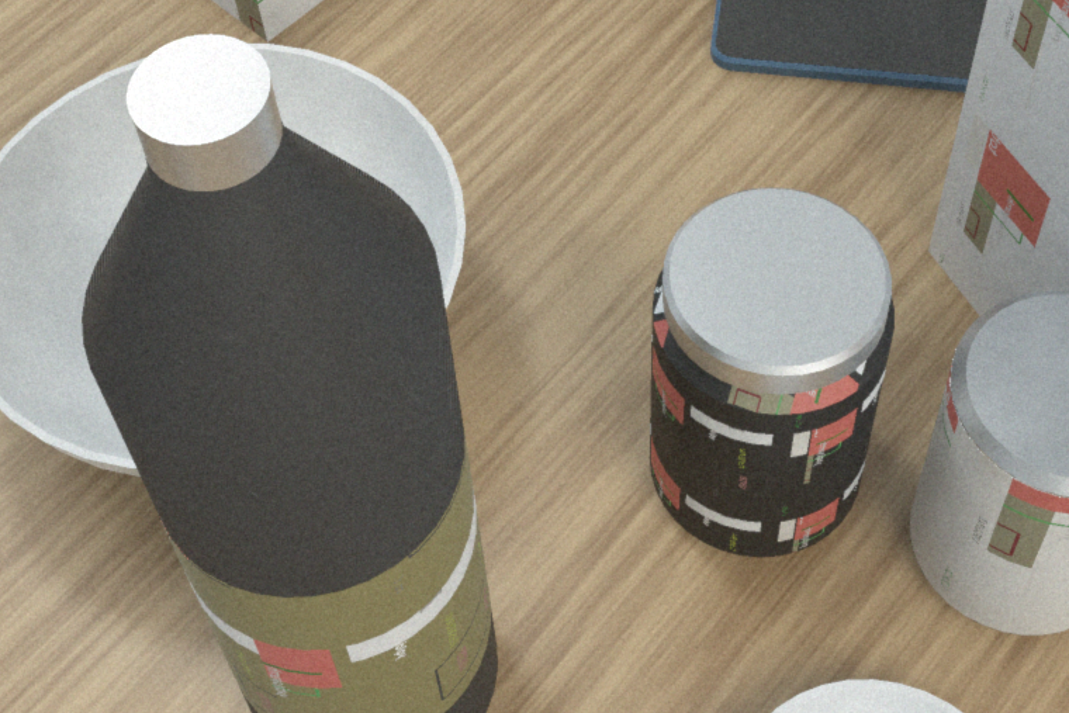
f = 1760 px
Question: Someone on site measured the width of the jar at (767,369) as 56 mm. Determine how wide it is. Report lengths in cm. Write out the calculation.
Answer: True span ~ 5.6 cm (as stated)
Answer: 5.6 cm
